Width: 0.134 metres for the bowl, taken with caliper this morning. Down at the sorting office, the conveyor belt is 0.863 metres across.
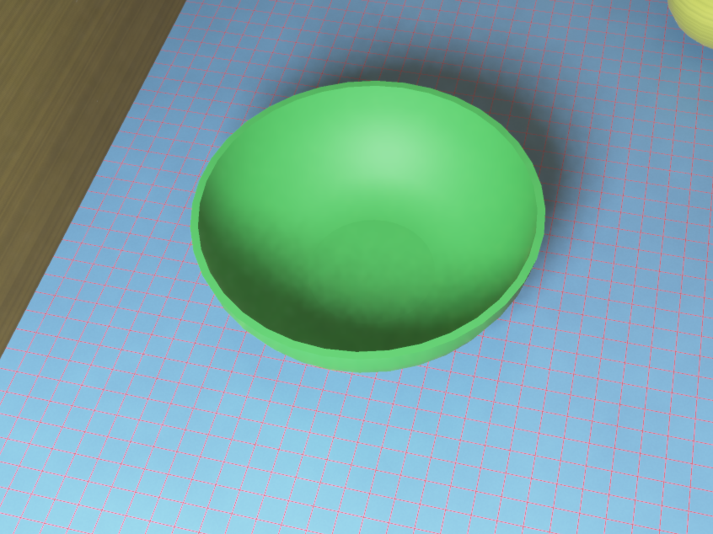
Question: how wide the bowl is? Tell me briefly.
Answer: The span of the bowl from edge to edge is 0.134 metres.

